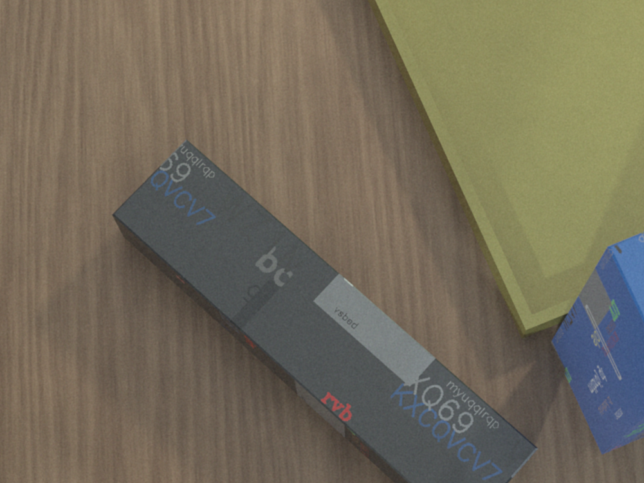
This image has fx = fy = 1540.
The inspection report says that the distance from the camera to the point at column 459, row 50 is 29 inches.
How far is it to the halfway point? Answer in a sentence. It works out to 14.5 inches.
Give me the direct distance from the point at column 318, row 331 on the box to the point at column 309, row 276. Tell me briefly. 1 inch
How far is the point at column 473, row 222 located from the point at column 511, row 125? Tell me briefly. Straight line: 2.1 inches.
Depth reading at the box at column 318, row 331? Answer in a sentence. It's 26.2 inches away.
